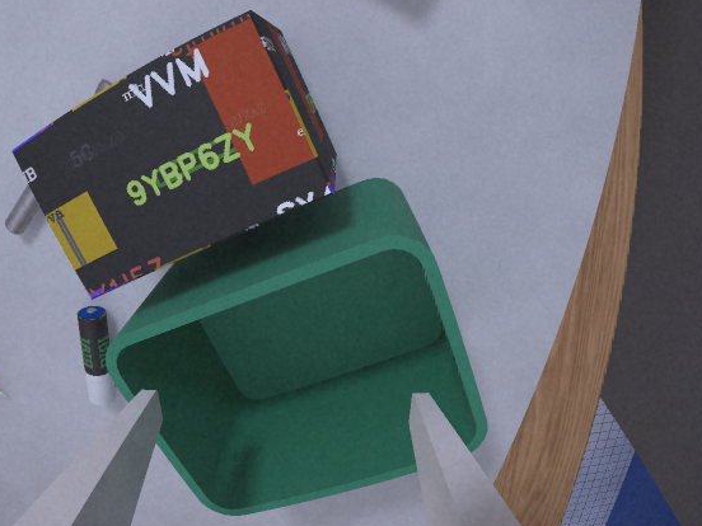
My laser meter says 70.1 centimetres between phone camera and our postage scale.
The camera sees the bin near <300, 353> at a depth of 22.9 centimetres.
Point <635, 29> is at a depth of 18 centimetres.
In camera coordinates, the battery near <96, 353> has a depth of 21.7 centimetres.
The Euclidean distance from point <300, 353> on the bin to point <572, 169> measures 14.6 centimetres.
